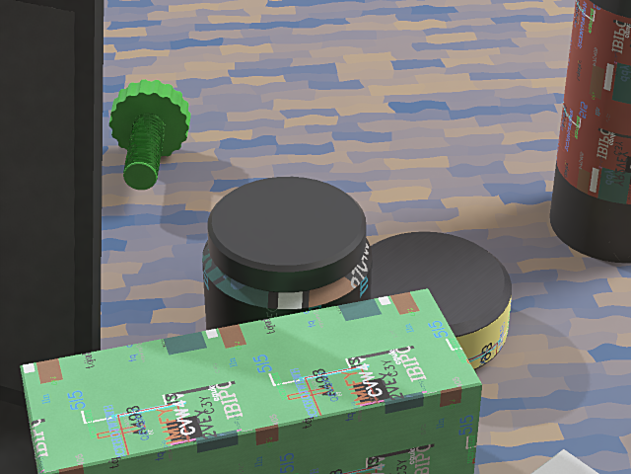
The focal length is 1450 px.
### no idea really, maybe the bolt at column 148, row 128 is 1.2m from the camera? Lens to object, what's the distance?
about 0.851m

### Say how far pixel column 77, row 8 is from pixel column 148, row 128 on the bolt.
about 0.255m

